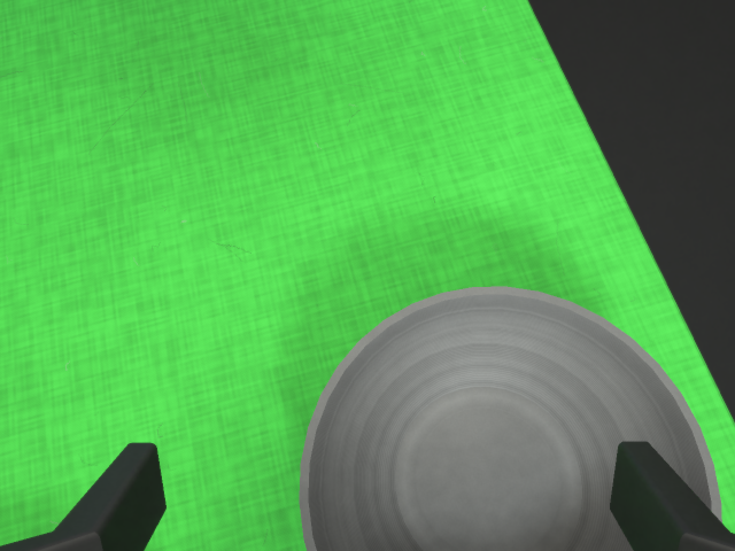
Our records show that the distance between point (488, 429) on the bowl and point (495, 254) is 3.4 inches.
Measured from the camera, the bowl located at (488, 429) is 9.6 inches away.
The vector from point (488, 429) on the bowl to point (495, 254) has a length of 3.4 inches.
